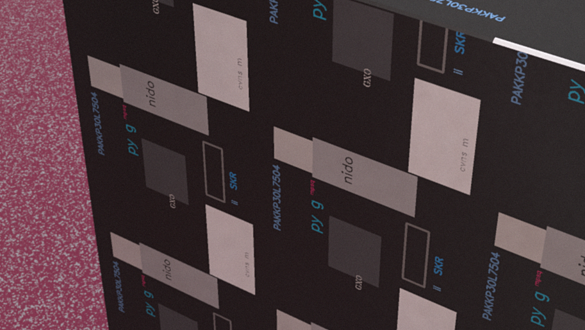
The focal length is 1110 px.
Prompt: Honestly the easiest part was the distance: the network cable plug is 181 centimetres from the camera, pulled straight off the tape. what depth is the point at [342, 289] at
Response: 37 centimetres.

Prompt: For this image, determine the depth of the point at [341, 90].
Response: Depth: 32.6 centimetres.

